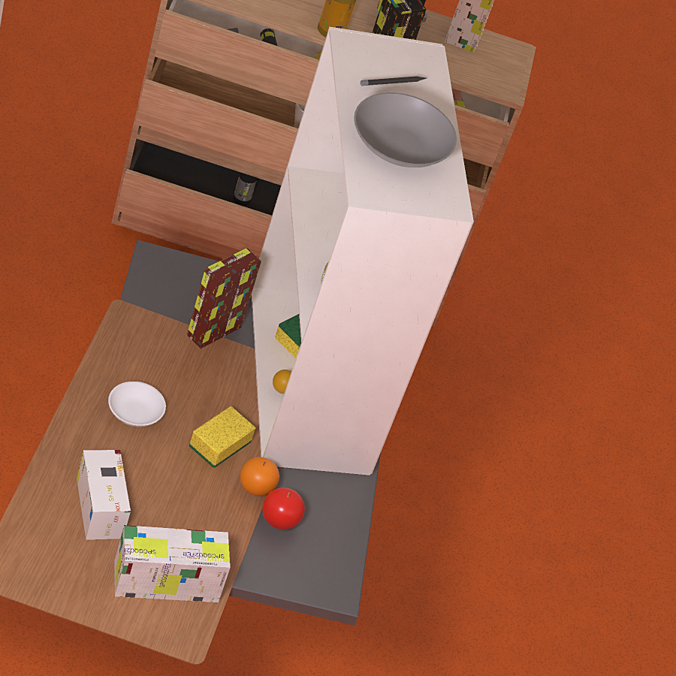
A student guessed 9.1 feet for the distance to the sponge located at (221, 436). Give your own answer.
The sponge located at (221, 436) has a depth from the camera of 10.9 feet.
